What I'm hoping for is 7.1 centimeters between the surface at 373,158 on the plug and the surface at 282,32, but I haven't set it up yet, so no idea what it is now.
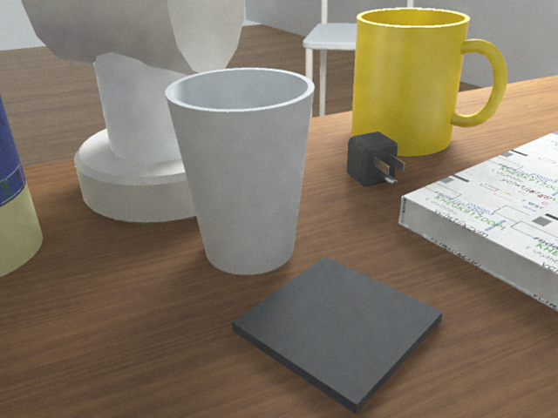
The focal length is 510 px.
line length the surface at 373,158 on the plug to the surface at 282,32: 442.2 centimeters
